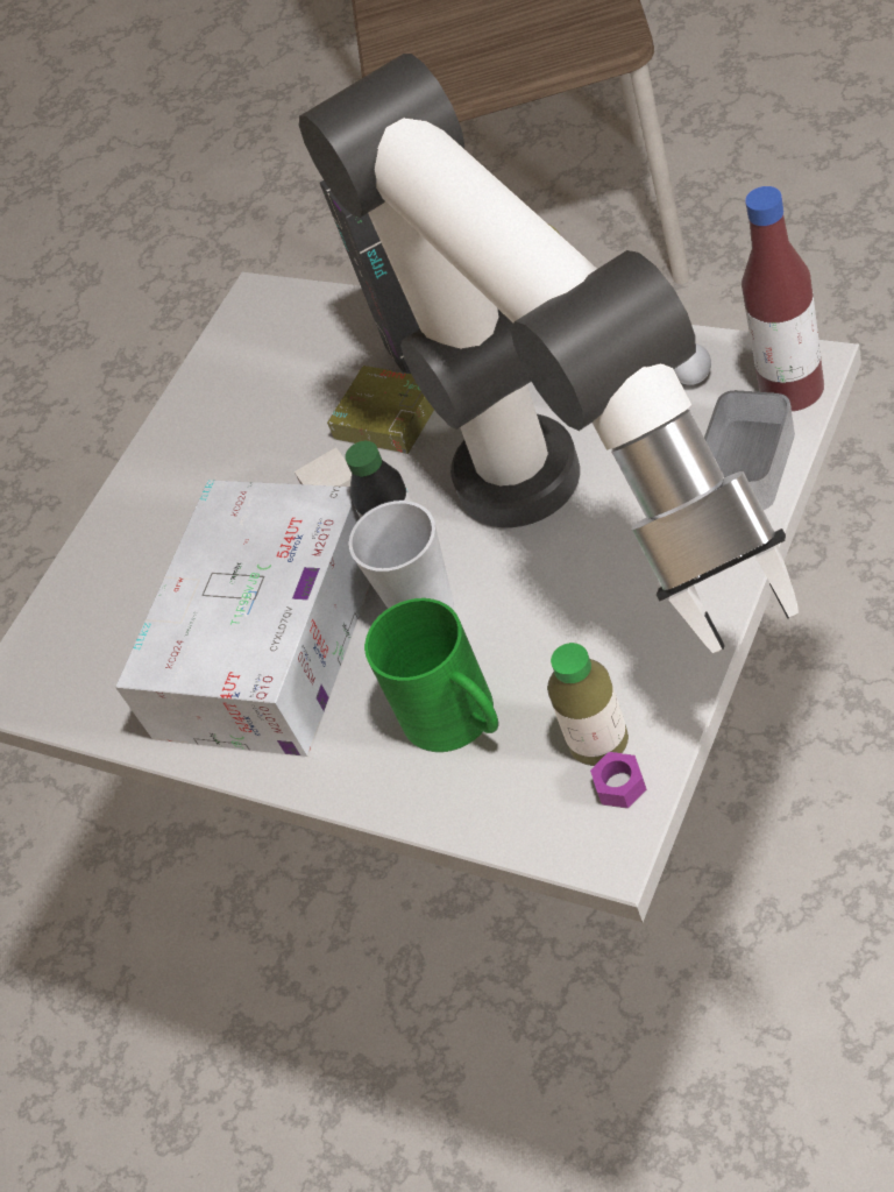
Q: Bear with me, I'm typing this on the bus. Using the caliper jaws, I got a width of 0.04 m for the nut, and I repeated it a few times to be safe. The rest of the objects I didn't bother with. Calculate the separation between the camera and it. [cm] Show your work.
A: Real size ≈ 4.0 cm (from the question)
Edge pixels: (597, 787), (641, 772)
Size in the image = √((641 - 597)² + (787 - 772)²) = 46 px
Focal length ≈ 1730 px
Distance = focal length × real size / size in the image = 1730 × 4.0 / 46 = 150.4 cm
